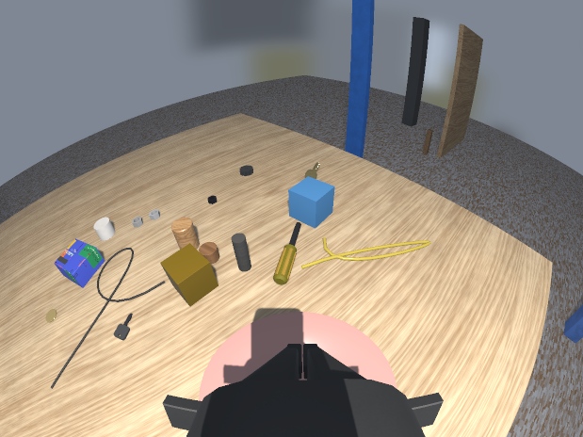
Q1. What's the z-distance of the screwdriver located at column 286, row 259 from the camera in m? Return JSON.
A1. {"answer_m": 0.341}

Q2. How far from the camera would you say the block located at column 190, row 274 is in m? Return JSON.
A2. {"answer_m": 0.286}

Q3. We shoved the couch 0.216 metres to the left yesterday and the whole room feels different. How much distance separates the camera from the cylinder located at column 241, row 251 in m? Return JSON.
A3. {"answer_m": 0.326}

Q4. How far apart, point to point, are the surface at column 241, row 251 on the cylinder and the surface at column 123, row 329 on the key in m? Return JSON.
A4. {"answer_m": 0.191}

